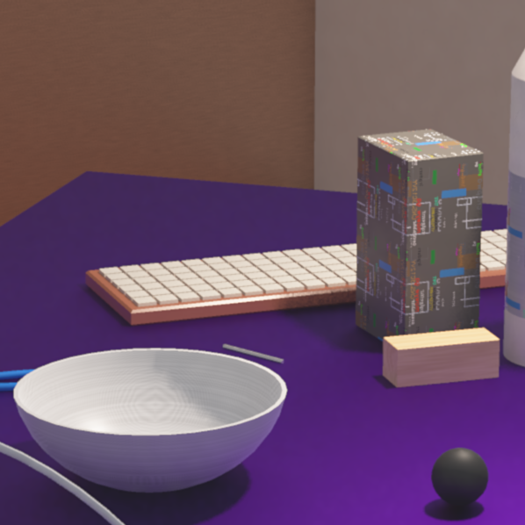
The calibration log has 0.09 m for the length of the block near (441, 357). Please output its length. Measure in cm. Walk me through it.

Physical size ≈ 9.0 cm, as given
There's nothing to calculate: the length is 9.0 cm.
